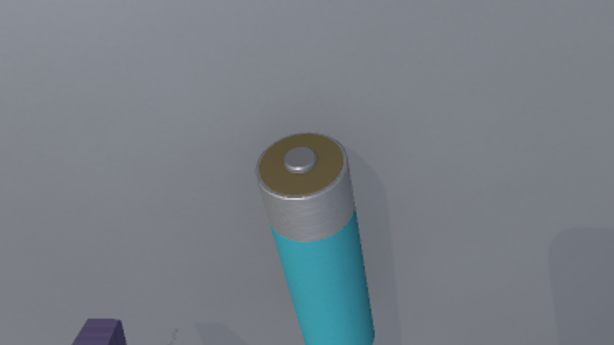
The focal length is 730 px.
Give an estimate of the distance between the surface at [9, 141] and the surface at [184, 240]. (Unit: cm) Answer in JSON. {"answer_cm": 3.5}
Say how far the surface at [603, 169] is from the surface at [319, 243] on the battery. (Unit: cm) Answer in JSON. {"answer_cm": 5.8}
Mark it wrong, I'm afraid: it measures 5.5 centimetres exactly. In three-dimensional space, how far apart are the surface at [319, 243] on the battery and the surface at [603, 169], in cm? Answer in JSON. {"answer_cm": 5.5}
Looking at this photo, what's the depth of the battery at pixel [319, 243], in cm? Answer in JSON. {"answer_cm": 10.8}
